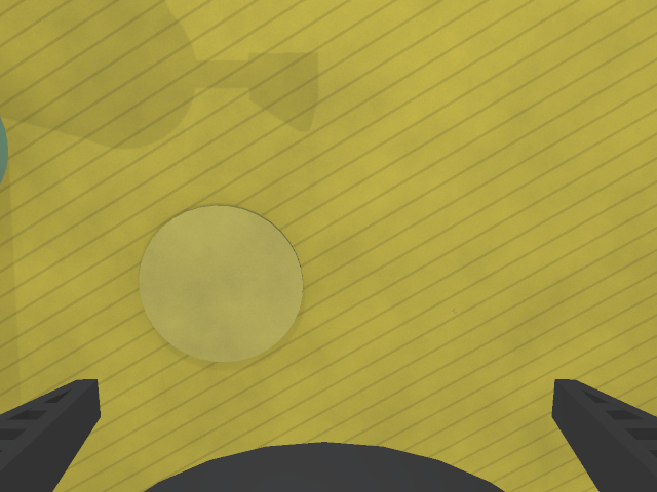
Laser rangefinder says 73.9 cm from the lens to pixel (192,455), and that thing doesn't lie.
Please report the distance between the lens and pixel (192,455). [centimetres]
73.9 centimetres.
